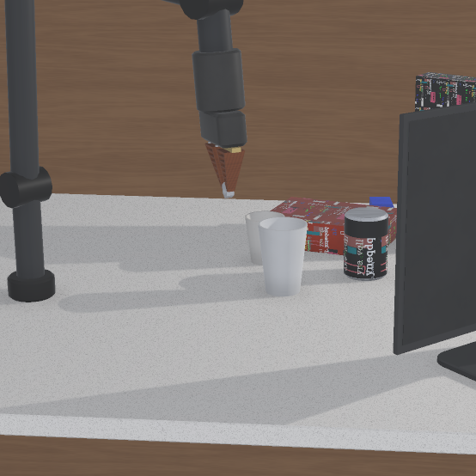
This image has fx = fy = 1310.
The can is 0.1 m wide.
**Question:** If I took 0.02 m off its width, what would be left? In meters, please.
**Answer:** Going by the figure you gave, it's 0.08 m.

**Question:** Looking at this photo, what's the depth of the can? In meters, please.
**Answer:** It's 3.02 m away.

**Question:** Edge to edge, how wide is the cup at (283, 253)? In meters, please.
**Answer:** 0.09 m wide.

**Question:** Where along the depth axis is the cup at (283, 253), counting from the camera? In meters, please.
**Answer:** The camera is 2.9 m from the cup at (283, 253).

